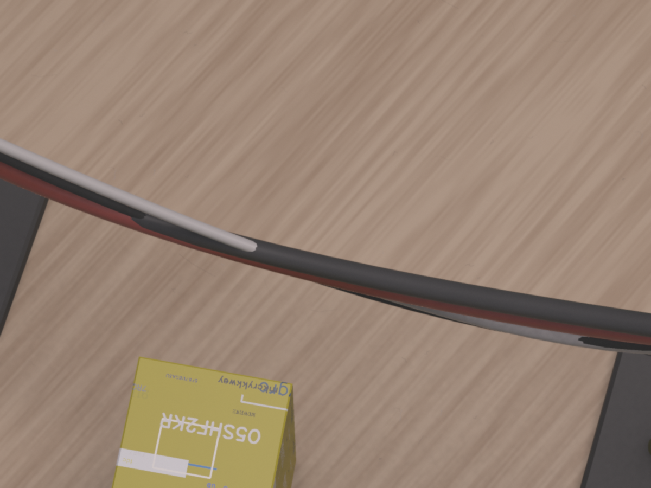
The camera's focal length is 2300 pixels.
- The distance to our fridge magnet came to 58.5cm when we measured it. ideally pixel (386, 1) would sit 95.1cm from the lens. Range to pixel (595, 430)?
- The camera is 119.9cm from pixel (595, 430).
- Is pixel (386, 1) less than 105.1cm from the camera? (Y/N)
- N
